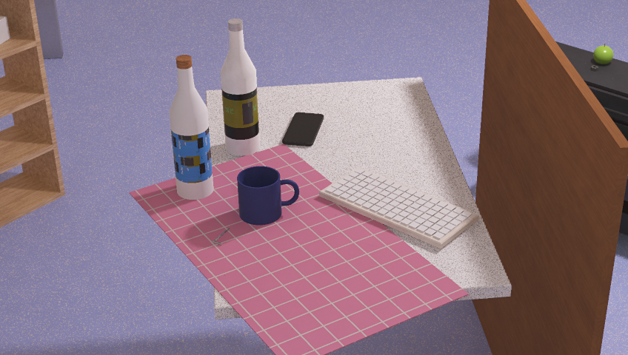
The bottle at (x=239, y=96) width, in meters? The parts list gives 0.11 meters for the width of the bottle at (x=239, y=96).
0.11

